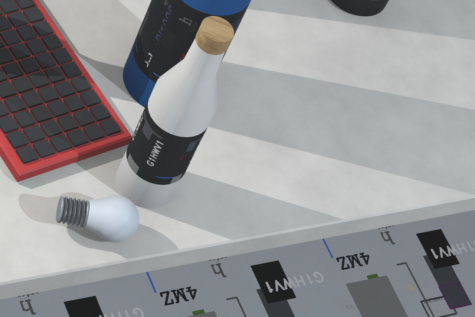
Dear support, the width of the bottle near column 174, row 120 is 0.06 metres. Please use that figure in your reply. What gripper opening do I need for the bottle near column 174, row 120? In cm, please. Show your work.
Physical size = 6.0 cm (from the question)
No estimate is needed, so the answer is 6.0 cm.
